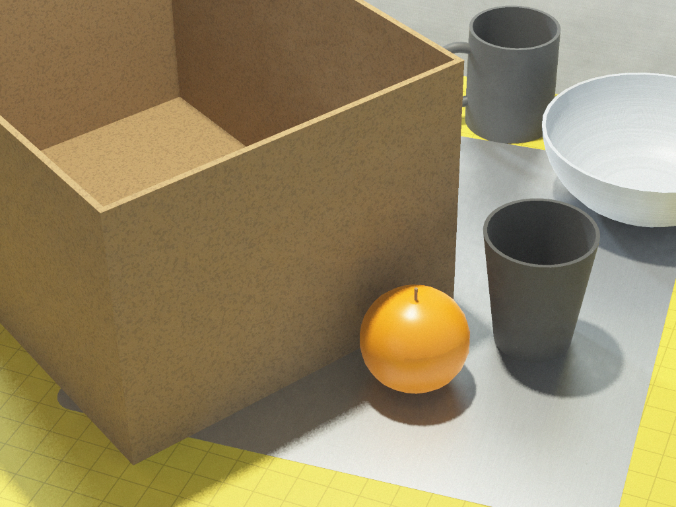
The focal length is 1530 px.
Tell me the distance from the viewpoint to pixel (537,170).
approx. 136.8 centimetres
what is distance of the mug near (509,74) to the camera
approx. 136 centimetres
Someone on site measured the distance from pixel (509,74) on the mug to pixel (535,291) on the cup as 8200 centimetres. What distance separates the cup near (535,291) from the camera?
approx. 110.8 centimetres
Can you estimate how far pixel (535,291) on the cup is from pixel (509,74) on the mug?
That 8200 centimetres doesn't fit this picture. I'd estimate 31.4 centimetres.
